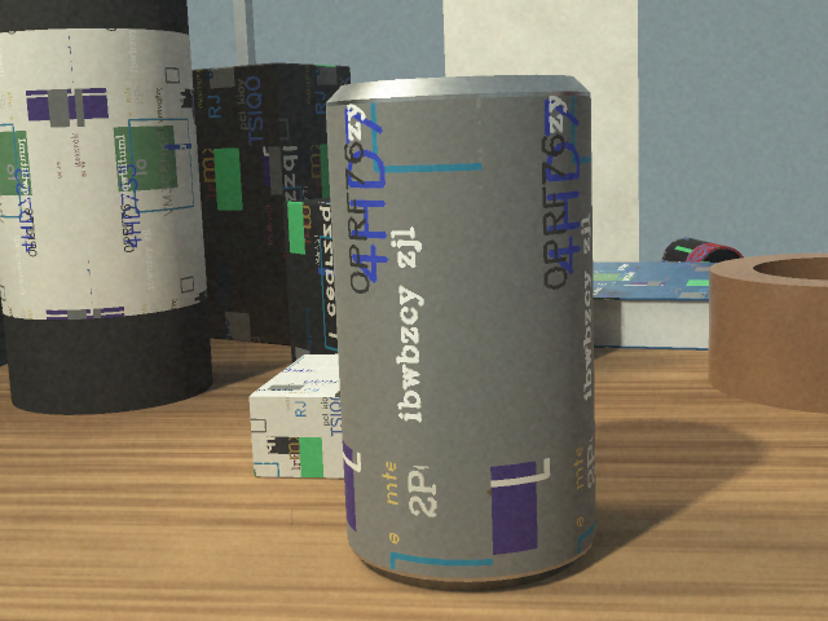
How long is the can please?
Roughly 12.1 cm.

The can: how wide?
Roughly 6.3 cm.

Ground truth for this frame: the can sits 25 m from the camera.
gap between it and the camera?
Roughly 25.2 cm. The 25 m figure must have the wrong number or unit.

